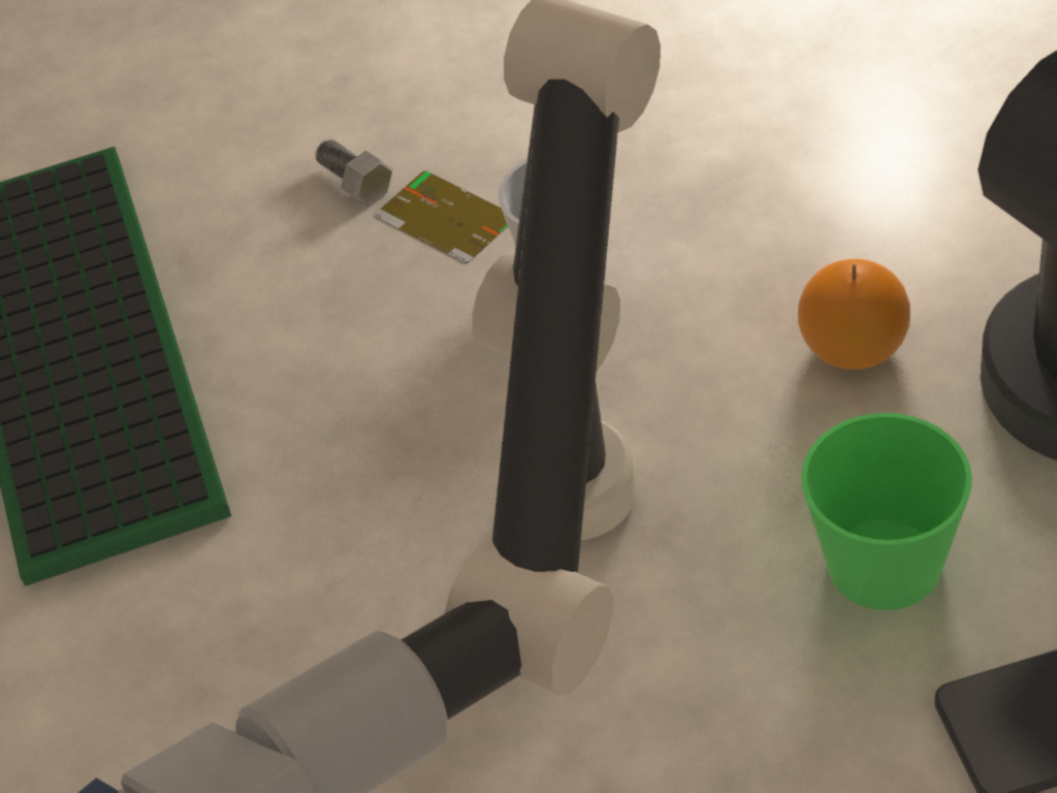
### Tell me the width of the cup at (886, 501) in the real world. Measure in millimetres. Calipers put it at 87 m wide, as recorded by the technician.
About 87 millimetres, going by the photo. Is 87 m a typo?

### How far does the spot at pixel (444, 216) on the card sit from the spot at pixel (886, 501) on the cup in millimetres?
approximately 391 millimetres

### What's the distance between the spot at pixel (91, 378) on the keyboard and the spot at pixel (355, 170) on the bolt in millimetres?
approximately 231 millimetres

